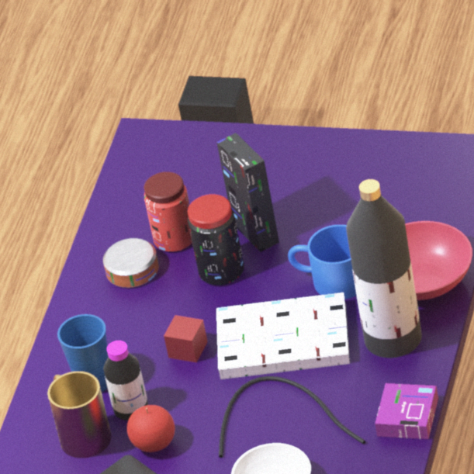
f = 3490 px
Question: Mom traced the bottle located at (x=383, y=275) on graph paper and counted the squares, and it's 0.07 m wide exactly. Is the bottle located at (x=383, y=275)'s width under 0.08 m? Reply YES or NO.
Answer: YES.

